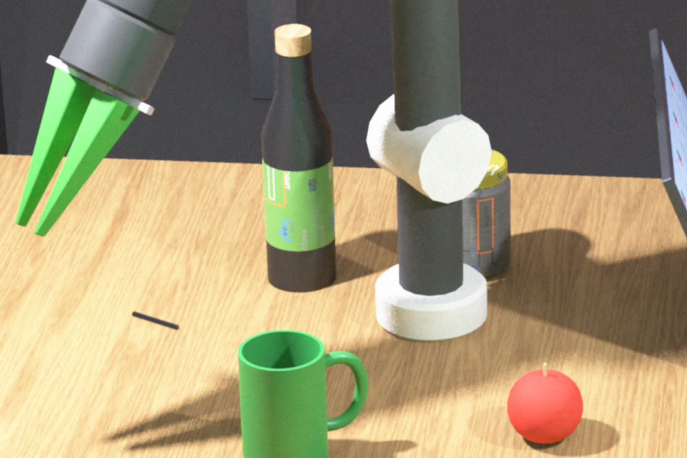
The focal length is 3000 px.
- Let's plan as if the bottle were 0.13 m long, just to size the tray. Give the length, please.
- around 0.24 m
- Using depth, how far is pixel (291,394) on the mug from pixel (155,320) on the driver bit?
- around 0.3 m
